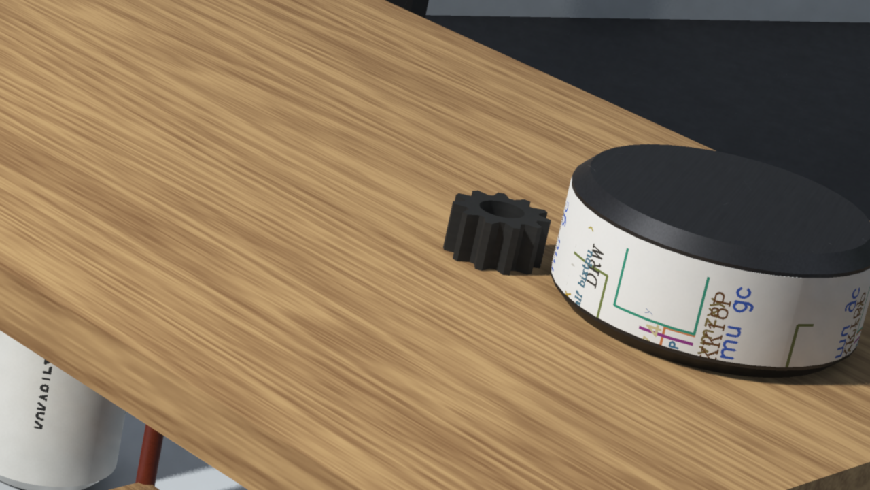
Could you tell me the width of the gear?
2.7 centimetres
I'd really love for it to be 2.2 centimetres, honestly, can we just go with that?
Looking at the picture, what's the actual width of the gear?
2.7 centimetres
